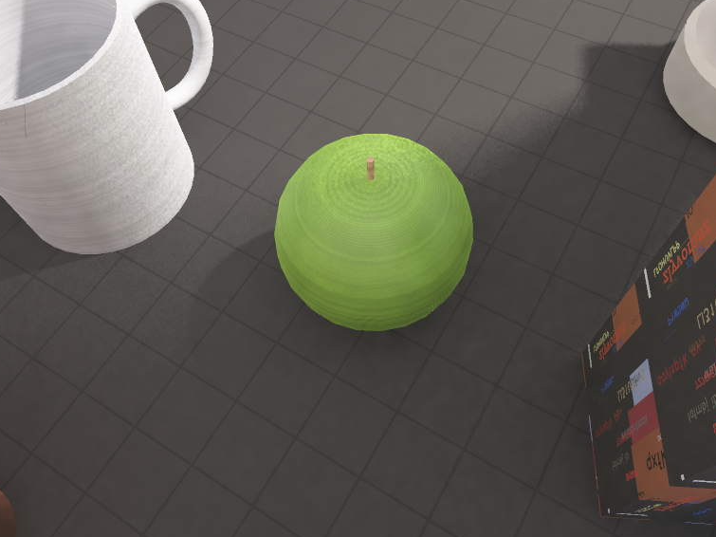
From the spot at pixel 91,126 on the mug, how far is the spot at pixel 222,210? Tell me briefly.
Roughly 8.5 centimeters in a straight line.

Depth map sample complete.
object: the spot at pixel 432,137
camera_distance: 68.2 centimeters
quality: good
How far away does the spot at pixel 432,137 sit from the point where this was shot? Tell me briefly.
That's 68.2 centimeters.

